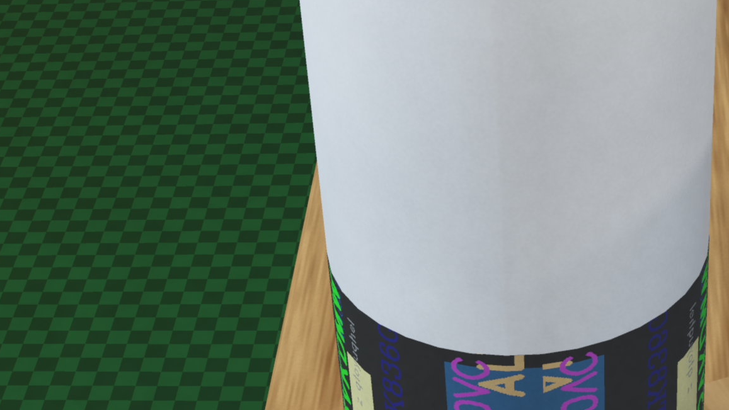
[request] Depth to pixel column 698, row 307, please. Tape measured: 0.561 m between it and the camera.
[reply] 0.561 m
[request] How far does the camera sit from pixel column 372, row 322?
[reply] 0.55 m
